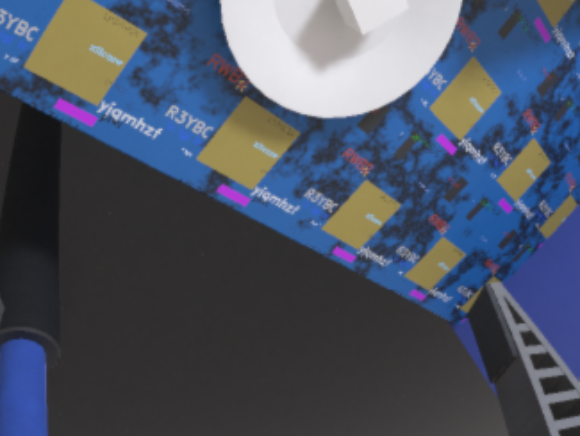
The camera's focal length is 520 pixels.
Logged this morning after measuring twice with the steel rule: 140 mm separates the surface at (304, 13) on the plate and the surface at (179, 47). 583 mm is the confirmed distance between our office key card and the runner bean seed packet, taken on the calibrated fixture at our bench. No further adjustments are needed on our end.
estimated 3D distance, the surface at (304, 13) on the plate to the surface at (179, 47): 140 mm
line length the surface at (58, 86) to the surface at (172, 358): 2006 mm
